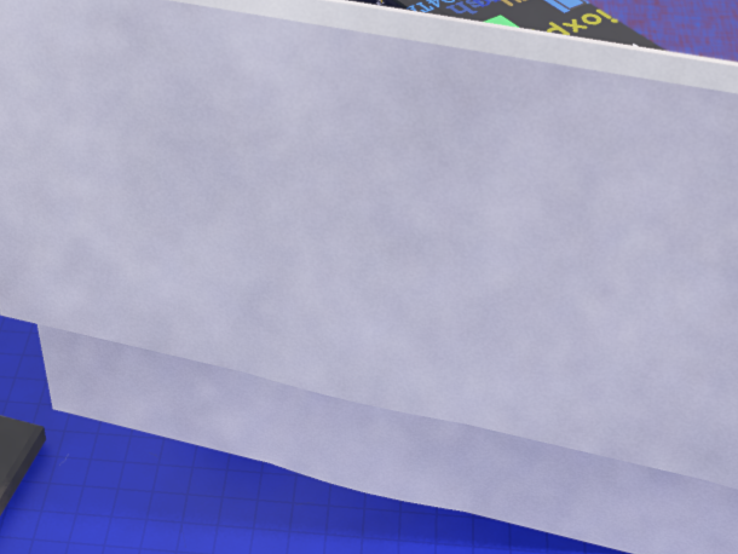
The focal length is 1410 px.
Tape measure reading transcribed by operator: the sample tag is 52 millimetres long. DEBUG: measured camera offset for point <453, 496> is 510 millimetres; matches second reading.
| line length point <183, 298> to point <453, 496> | 130 millimetres |
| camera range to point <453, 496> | 510 millimetres |
